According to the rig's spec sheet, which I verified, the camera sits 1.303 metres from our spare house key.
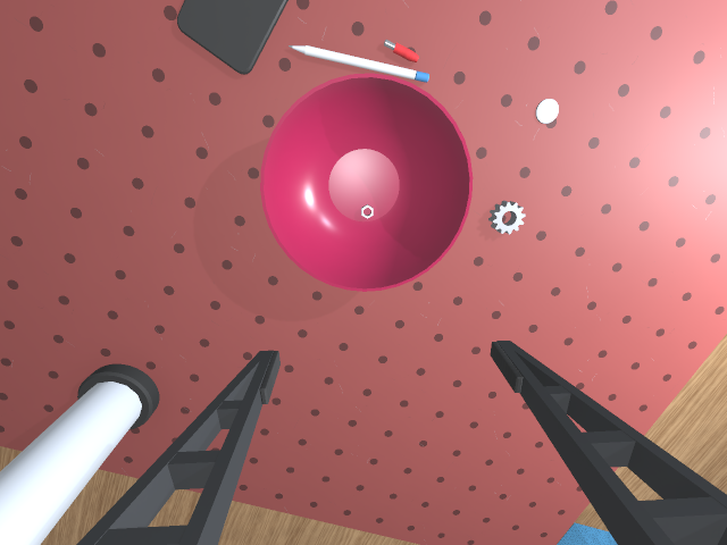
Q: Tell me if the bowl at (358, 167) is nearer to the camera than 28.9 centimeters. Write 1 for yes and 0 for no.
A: 0
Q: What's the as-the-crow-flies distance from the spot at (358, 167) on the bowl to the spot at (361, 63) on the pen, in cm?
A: roughly 9.7 centimeters
